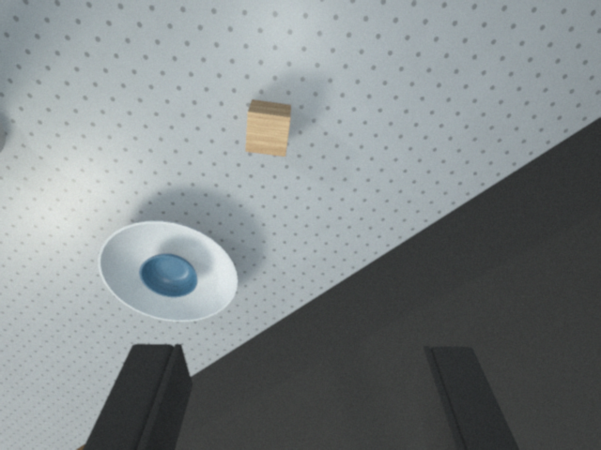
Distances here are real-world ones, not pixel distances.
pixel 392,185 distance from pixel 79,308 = 52.9 cm
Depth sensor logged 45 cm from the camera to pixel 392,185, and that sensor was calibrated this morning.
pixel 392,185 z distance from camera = 45 cm
